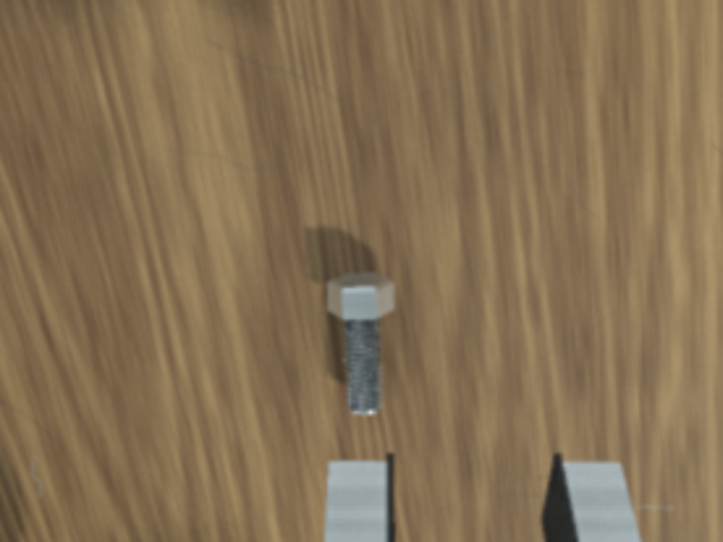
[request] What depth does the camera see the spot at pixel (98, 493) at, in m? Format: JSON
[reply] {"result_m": 0.163}
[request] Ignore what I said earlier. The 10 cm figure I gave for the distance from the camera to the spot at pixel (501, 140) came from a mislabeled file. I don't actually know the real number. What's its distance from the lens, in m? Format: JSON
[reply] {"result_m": 0.143}
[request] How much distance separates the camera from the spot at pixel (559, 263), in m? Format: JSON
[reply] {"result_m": 0.148}
